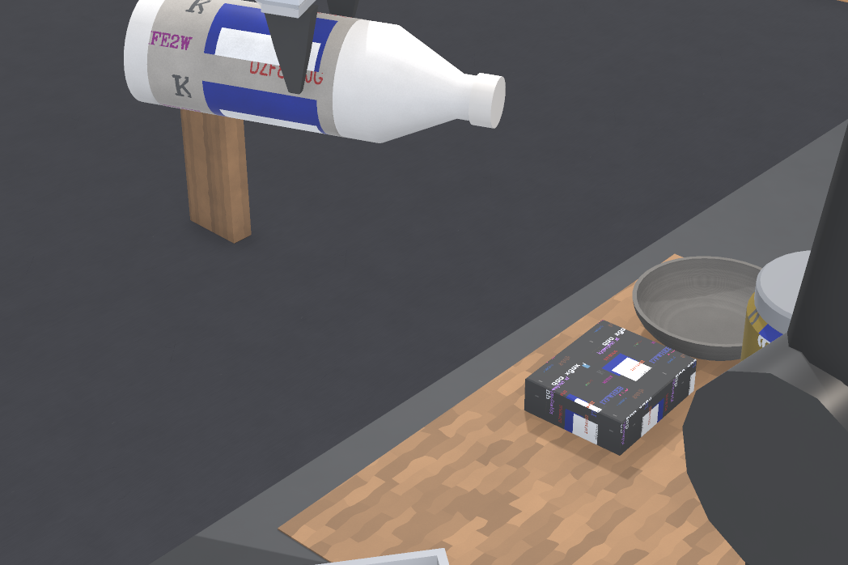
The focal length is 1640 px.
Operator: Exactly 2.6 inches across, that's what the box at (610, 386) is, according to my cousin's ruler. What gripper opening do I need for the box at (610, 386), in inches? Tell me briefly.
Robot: 2.6 inches wide.
